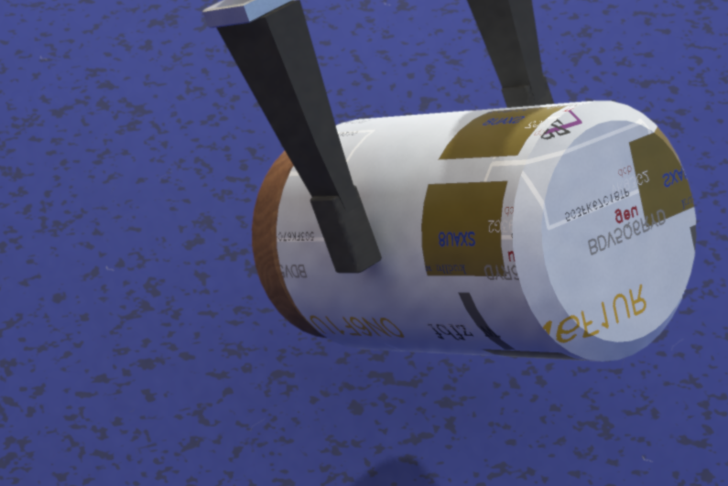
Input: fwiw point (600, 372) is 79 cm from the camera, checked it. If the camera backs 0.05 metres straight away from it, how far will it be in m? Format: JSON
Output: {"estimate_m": 0.84}
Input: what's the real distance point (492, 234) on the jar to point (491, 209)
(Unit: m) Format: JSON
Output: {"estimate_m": 0.008}
